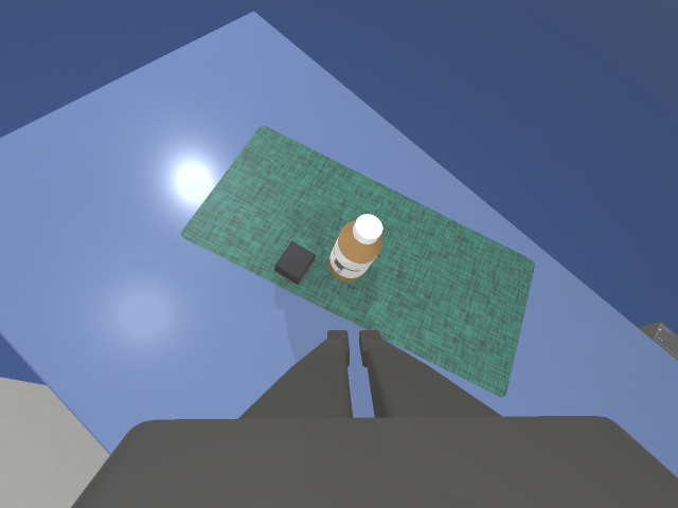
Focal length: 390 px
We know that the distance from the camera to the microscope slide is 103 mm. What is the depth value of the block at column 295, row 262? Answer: The block at column 295, row 262 is at a depth of 469 mm.
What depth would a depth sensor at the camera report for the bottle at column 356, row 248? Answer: Along the camera's viewing axis, the bottle at column 356, row 248 is 421 mm out.
